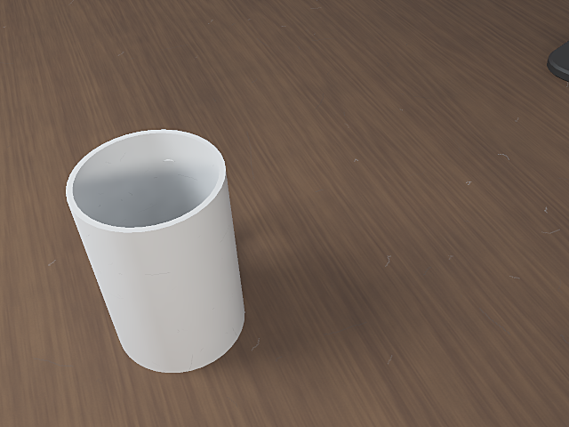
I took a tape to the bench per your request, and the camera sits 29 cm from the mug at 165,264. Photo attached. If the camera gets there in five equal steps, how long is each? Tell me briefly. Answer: It works out to 5.8 cm.
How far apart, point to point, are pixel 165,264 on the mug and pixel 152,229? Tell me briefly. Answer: I get 2.3 cm.
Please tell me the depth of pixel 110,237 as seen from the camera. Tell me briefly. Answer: 27.8 cm from the camera.
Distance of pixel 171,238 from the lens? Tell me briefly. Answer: The camera is 28.1 cm from pixel 171,238.
